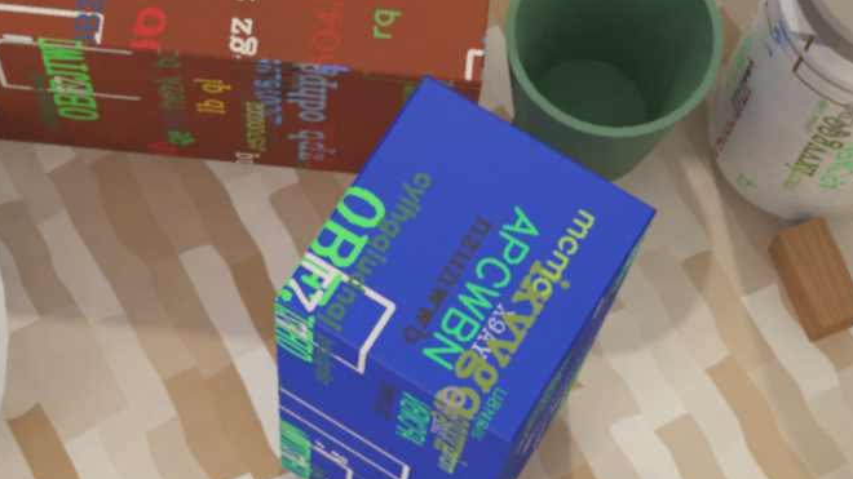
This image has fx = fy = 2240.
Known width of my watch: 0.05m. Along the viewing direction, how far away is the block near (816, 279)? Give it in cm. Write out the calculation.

Actual size ≈ 2.1 cm
Opposite edges: (788, 292), (845, 265)
Apparent size = √((845 − 788)² + (292 − 265)²) = 63 px
Distance = focal length × actual size / apparent size = 2240 × 2.1 / 63 = 74.7 cm
